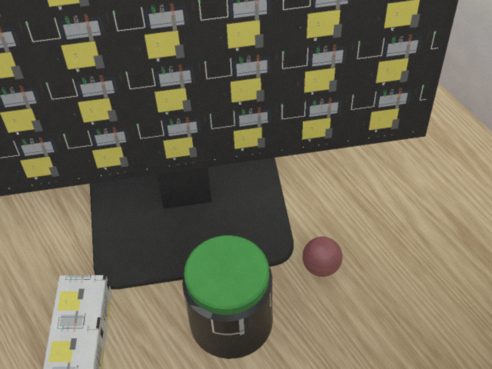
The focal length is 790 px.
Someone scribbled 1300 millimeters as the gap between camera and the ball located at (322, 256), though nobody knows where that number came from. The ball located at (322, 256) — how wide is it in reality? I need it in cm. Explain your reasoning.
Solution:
Distance from the camera ≈ 82.4 cm
Opposite edges: (302, 256), (342, 256)
Apparent span = 342 − 302 = 40 px
Physical span = distance from the camera × apparent span / focal length = 82.4 × 40 / 790 = 4.2 cm
